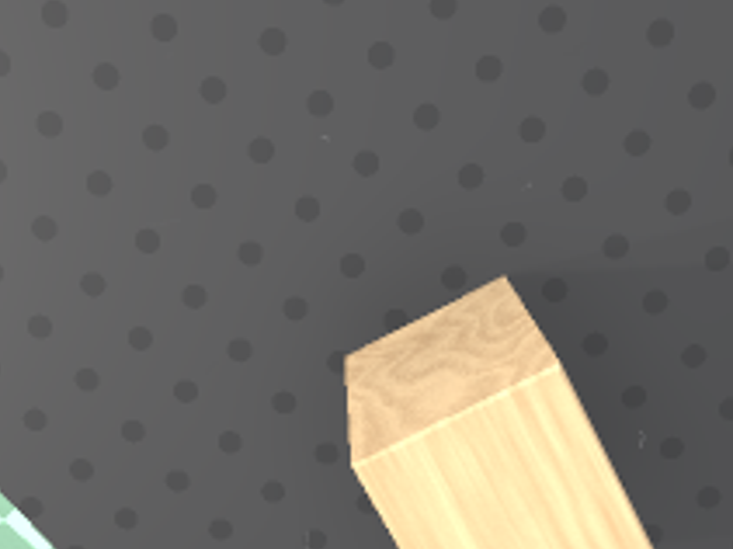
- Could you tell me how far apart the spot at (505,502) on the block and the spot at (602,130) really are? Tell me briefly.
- Looks like 11 centimeters.
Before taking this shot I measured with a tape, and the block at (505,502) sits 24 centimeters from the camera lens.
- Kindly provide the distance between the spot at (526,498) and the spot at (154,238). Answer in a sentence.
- It comes to 13 centimeters.
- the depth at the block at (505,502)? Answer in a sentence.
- You said it's 24 centimeters.
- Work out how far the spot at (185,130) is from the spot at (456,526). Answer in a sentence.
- It comes to 13 centimeters.
